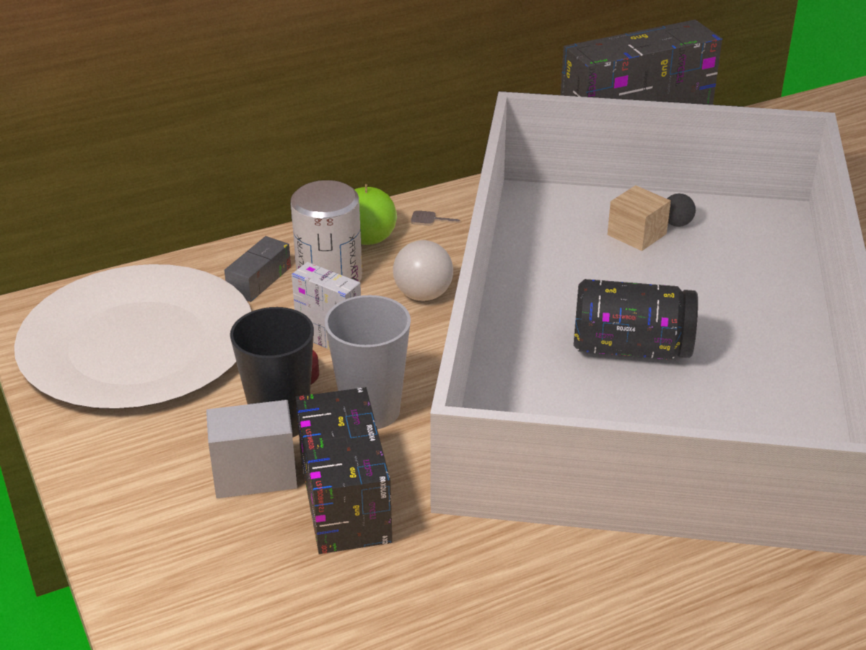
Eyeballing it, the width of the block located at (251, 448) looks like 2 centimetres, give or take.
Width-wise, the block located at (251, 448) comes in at 7 centimetres.
